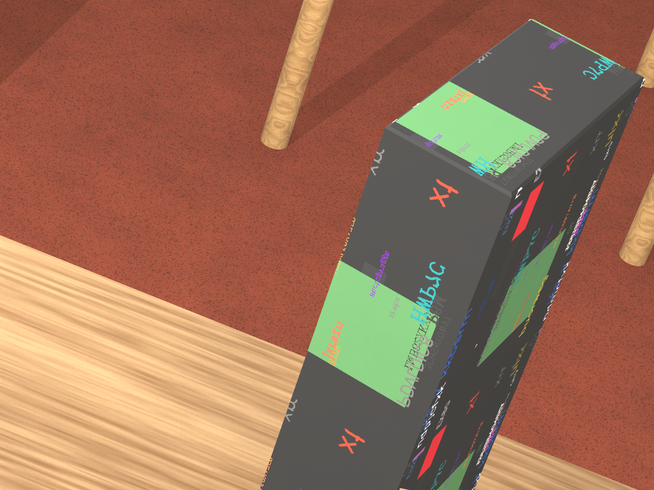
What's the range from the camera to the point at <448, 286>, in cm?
60 cm.

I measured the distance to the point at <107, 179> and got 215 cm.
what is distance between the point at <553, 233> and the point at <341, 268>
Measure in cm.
7 cm.

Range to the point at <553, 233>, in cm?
65 cm.

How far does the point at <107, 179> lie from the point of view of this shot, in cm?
215 cm.

